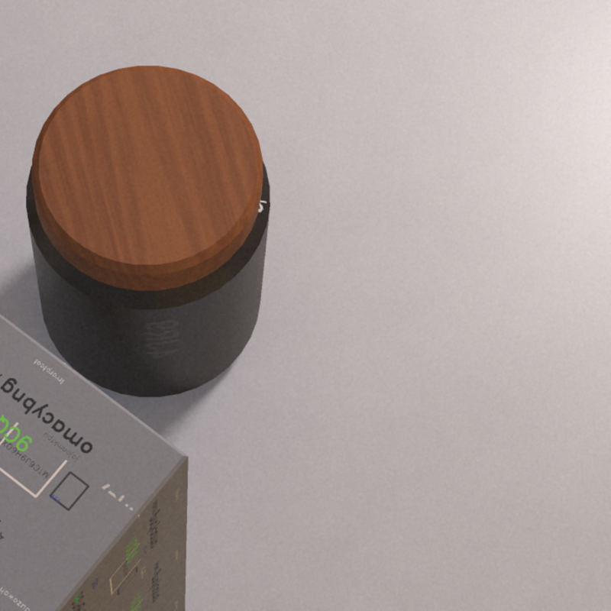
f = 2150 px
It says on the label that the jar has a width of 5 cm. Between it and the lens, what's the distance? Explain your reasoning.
Real size = 5.0 cm (given)
Edge pixels: (30, 231), (267, 231)
Apparent size = 267 - 30 = 237 px
Depth = focal length * real size / apparent size = 2150 * 5.0 / 237 = 45.4 cm
